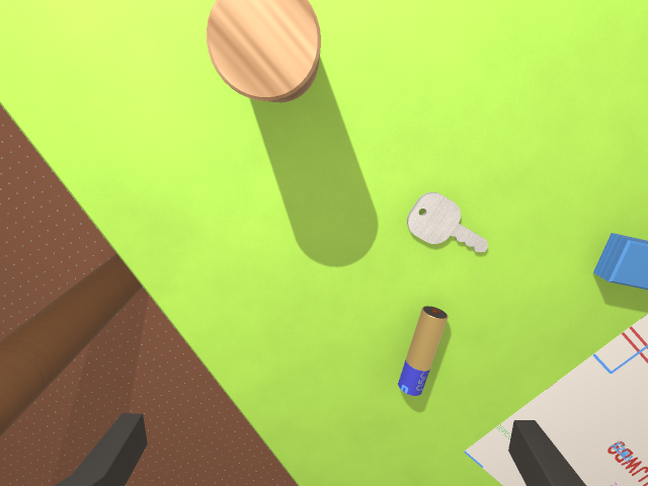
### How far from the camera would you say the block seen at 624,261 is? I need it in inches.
8.2 in

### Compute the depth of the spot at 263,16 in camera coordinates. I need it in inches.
5.1 in

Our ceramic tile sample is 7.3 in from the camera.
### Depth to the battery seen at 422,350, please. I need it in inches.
8.8 in

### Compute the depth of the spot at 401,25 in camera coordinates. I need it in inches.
7.3 in

